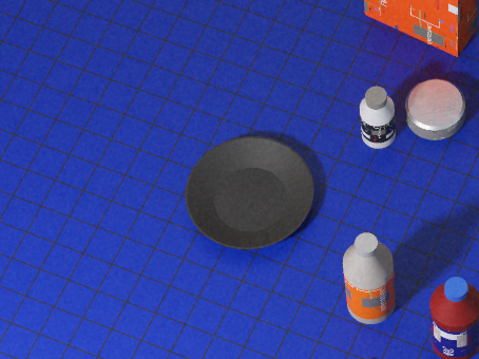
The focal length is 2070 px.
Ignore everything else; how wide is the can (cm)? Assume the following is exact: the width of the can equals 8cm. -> 8cm
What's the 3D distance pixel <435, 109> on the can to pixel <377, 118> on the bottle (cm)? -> About 9cm
